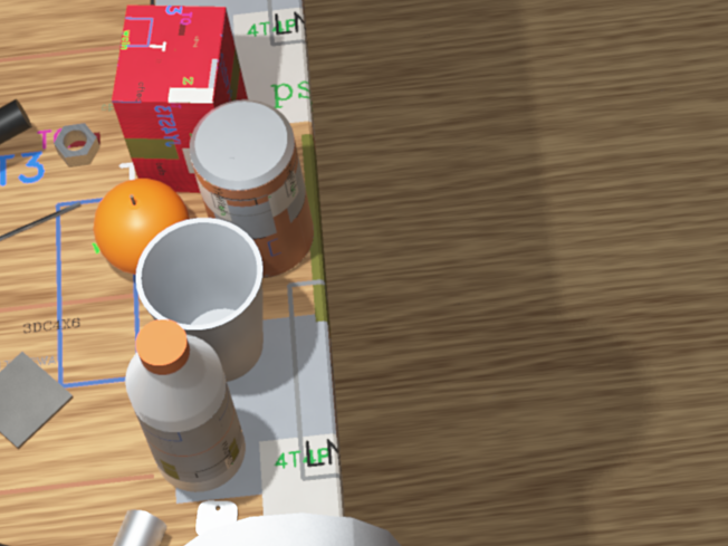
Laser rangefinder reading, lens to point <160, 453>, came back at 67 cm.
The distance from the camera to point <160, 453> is 67 cm.
